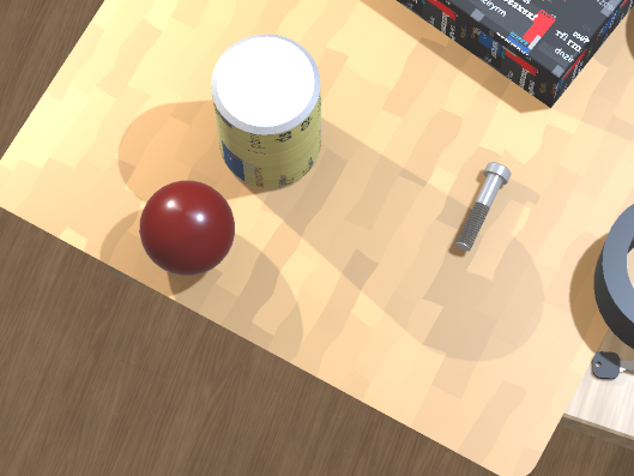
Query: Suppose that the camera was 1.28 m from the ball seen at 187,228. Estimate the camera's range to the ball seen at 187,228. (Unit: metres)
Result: 1.28
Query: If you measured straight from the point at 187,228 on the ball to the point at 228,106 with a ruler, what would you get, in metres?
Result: 0.08
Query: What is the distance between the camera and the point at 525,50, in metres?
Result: 1.33
